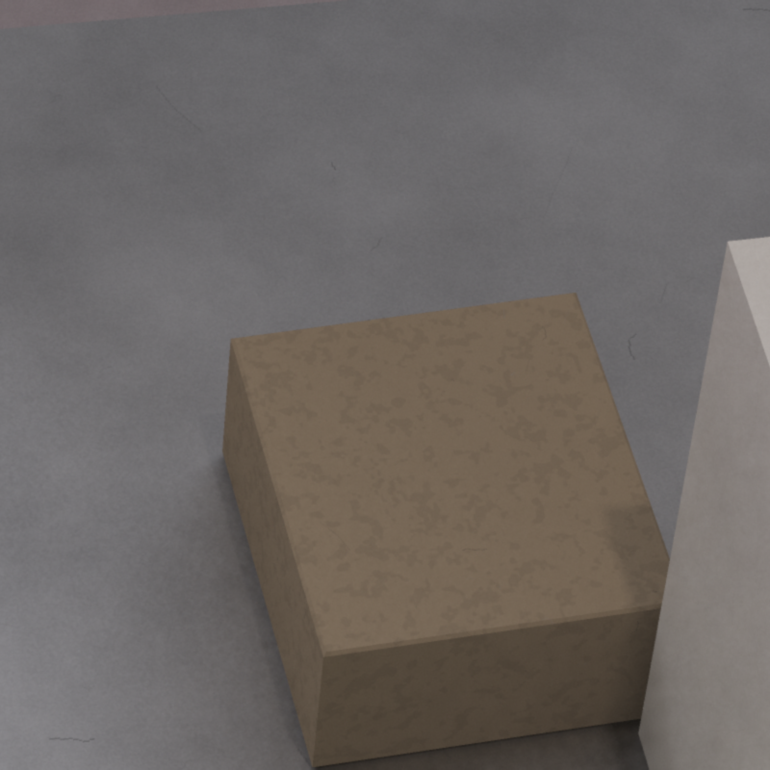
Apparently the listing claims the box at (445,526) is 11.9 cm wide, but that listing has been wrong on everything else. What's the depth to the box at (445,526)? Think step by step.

True size: about 9.6 cm
Edge pixels: (252, 555), (646, 497)
Size in pixels = sqrt((646 - 252)^2 + (555 - 497)^2) = 398 px
Focal length: about 5110 px
Depth = focal length * true size / size in pixels = 5110 * 9.6 / 398 = 123.3 cm
